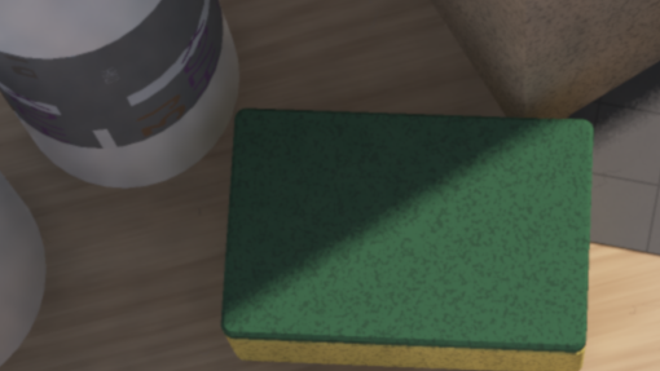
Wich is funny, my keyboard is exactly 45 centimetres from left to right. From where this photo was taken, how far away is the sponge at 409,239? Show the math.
Actual span ≈ 9.0 cm
Endpoints: (227, 234), (589, 247)
Span in the image = √((589 - 227)² + (247 - 234)²) = 362 px
Focal length ≈ 2520 px
Depth = focal length · actual span / span in the image = 2520 · 9.0 / 362 = 62.7 cm
